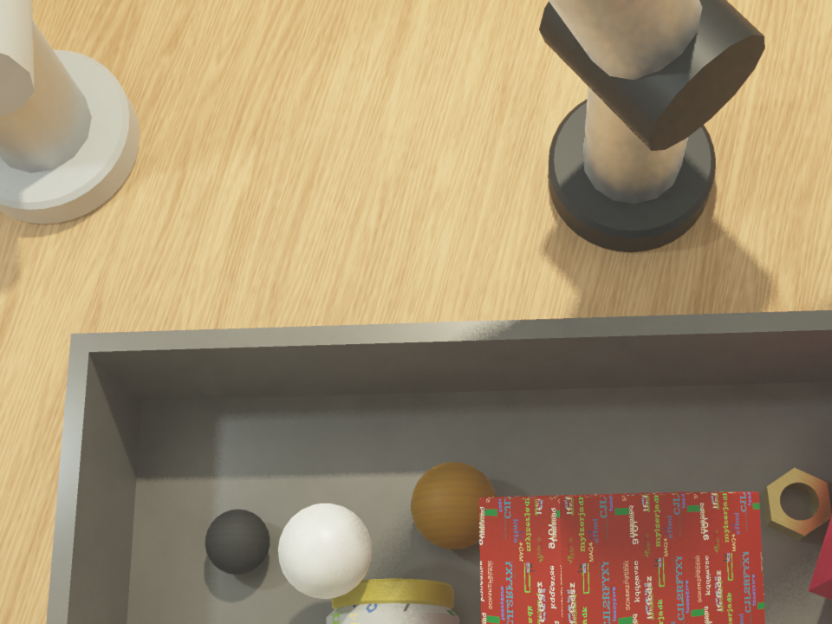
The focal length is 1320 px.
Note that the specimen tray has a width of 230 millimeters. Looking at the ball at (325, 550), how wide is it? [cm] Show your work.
Depth ≈ 78.6 cm
Opposite edges: (278, 551), (371, 551)
Size in pixels = 371 − 278 = 93 px
Real size = depth × size in pixels / focal length = 78.6 × 93 / 1320 = 5.5 cm
